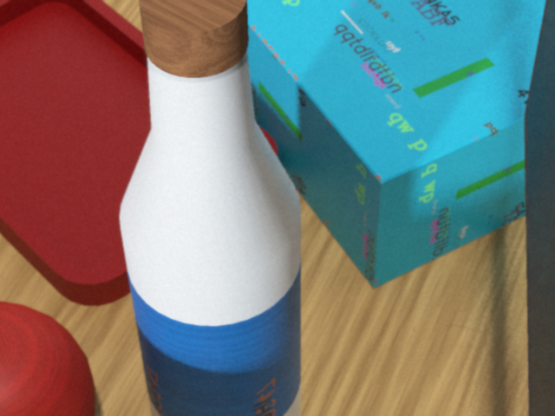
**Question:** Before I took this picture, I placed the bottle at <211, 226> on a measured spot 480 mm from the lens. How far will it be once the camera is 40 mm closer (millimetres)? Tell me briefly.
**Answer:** That would be 440 mm.

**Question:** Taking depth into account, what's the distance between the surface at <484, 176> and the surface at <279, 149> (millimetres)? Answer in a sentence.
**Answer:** A string stretched from the surface at <484, 176> to the surface at <279, 149> would measure 124 mm.

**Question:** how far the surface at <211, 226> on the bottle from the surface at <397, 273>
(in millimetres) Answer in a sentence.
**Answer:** The Euclidean distance from the surface at <211, 226> on the bottle to the surface at <397, 273> measures 233 mm.

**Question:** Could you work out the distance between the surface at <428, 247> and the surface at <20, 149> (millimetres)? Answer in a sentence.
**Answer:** The vector from the surface at <428, 247> to the surface at <20, 149> has a length of 242 mm.

